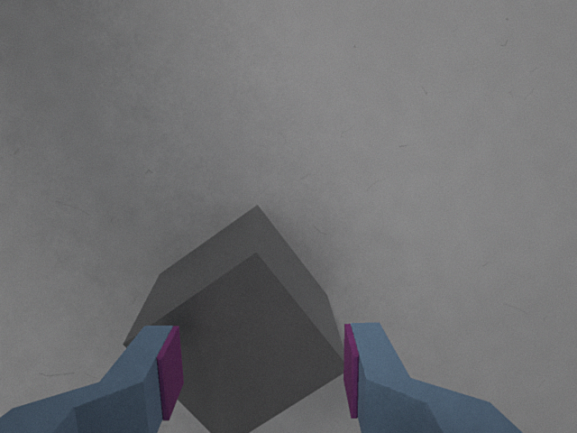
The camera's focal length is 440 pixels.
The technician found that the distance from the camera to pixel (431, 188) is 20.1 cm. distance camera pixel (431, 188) 20.1 cm.
